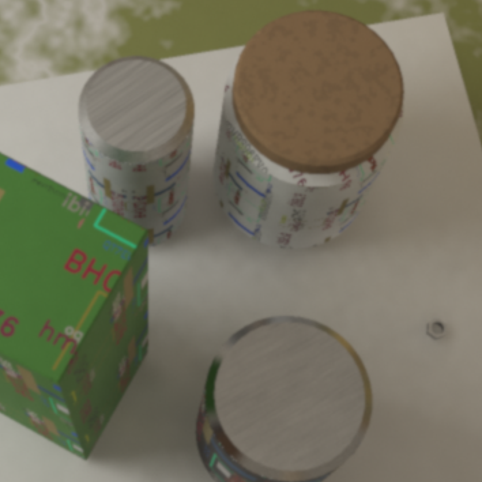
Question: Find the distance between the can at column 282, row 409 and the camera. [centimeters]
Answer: The can at column 282, row 409 sits about 52.1 cm away.

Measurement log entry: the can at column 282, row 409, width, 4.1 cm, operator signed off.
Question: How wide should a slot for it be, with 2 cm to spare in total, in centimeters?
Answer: That comes to 6.1 cm.

